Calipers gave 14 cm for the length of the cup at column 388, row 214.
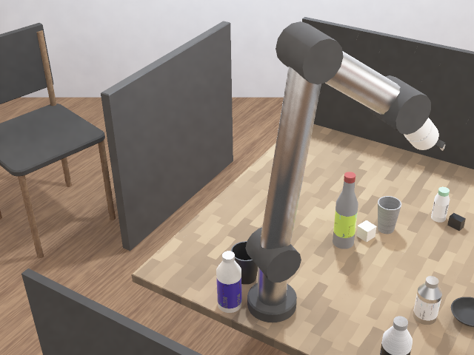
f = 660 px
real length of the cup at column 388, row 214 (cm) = 14
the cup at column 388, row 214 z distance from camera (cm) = 245
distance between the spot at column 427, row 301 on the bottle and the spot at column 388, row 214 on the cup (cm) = 45
